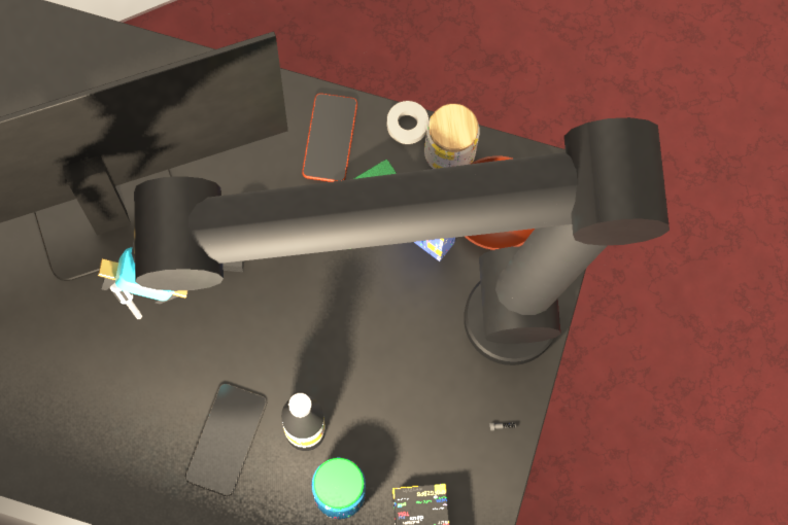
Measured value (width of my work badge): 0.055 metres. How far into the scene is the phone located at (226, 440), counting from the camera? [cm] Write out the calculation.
Physical size ≈ 15.9 cm
Endpoints: (207, 489), (244, 389)
Apparent size = √((244 - 207)² + (489 - 389)²) = 107 px
Focal length ≈ 1660 px
Distance = focal length × physical size / apparent size = 1660 × 15.9 / 107 = 246.7 cm
